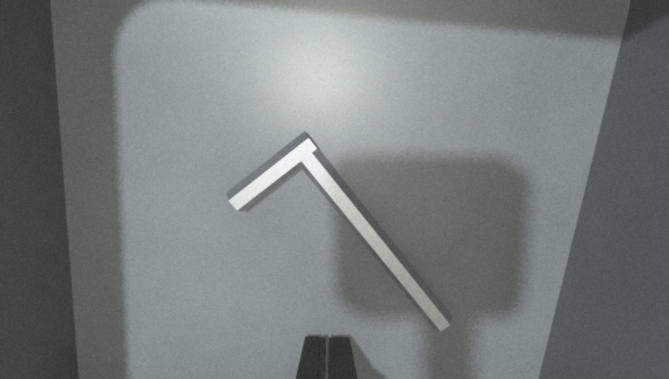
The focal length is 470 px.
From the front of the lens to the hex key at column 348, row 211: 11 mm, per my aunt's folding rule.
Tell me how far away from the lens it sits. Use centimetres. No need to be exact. Roughly 11 centimetres. The 11 mm figure must have the wrong number or unit.
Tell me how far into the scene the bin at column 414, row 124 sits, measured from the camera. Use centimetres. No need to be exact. 11 centimetres
